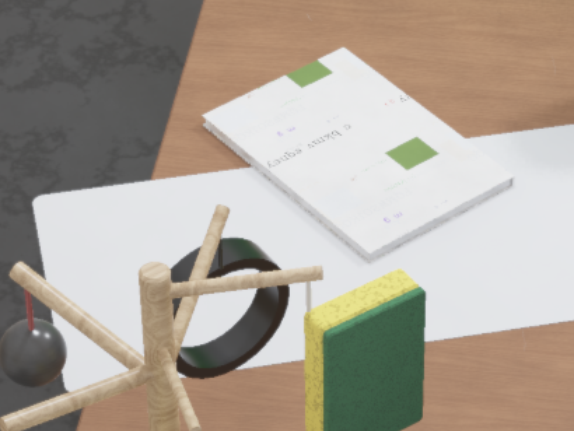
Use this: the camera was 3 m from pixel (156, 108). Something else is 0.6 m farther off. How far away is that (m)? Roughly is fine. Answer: 3.6 m.
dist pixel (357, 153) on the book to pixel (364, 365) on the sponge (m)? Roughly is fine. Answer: 0.4 m.
